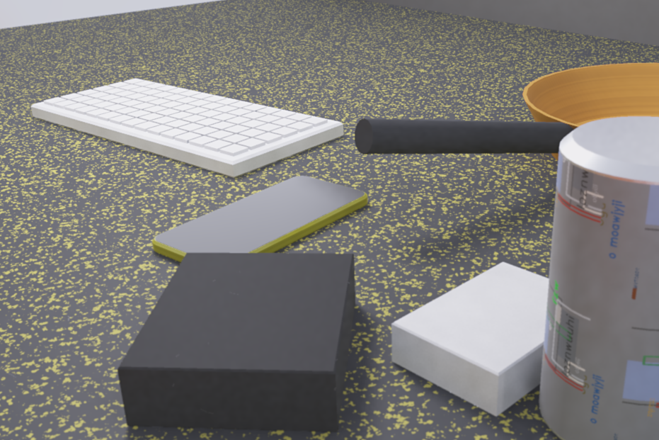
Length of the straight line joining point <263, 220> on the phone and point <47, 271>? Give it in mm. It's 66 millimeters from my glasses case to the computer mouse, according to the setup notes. My estimate is 137 millimeters.
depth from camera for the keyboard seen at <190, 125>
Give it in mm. Estimated at 692 millimeters.
